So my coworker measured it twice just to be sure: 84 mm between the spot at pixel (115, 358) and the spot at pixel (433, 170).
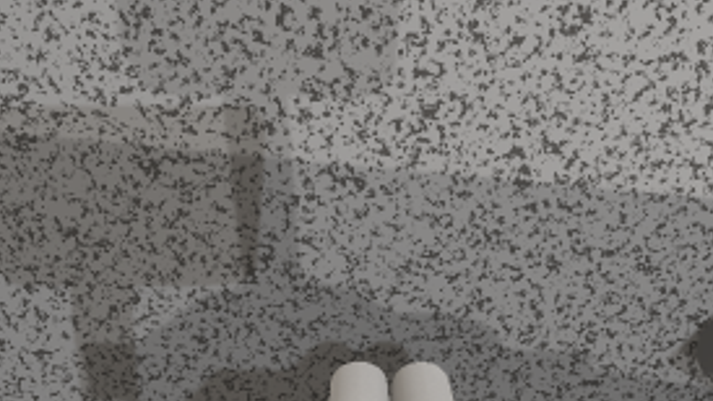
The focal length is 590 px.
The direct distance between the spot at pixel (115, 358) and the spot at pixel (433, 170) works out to 84 mm.
